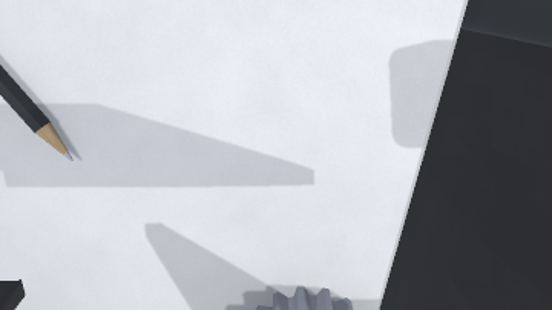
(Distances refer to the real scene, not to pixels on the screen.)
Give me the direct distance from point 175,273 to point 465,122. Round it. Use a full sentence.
The direct distance between point 175,273 and point 465,122 works out to 32 in.
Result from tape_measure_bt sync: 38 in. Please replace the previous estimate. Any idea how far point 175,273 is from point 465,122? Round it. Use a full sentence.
The Euclidean distance from point 175,273 to point 465,122 measures 38 in.
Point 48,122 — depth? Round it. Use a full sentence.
Point 48,122 is at a depth of 7 in.
